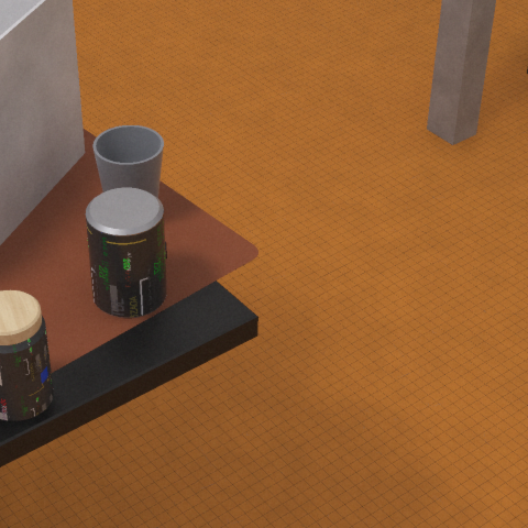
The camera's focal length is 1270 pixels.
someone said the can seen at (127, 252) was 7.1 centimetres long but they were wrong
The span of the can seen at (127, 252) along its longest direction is 12.5 centimetres.
